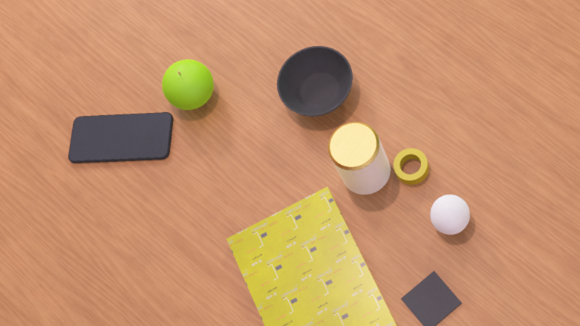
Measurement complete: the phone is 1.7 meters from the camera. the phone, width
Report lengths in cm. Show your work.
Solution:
Depth ≈ 170.0 cm (your figure)
Edge pixels: (120, 114), (122, 160)
Size in the image = √((122 - 120)² + (160 - 114)²) = 46 px
Focal length ≈ 1110 px
True size = depth · size in the image / focal length = 170.0 · 46 / 1110 = 7.0 cm
